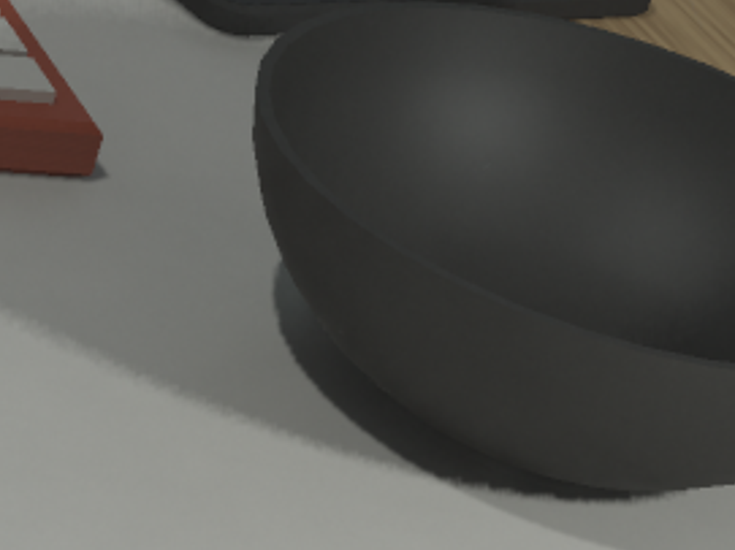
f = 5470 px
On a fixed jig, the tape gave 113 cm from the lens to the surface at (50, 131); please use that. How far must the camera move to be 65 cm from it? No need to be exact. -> 48 cm
